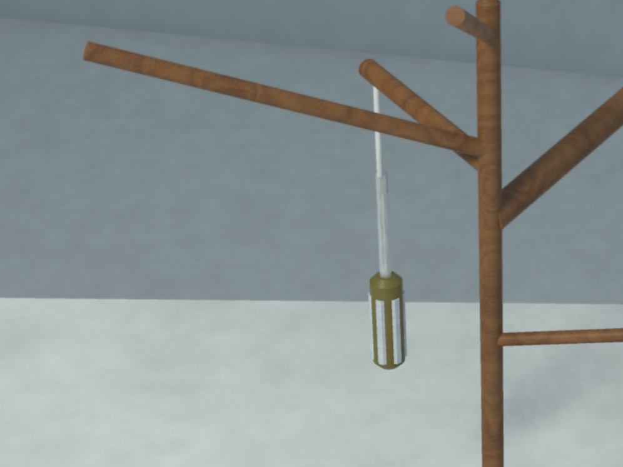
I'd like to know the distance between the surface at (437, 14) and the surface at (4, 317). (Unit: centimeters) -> Straight line: 252.3cm.
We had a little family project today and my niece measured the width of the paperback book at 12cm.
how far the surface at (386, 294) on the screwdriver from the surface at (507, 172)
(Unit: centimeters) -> 231.4cm
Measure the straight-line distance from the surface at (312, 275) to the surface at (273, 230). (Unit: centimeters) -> Around 17.2cm.
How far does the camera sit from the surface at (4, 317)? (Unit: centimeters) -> I'd estimate 118.2cm.
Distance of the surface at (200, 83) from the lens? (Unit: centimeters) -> It's roughly 72.9cm from the lens.
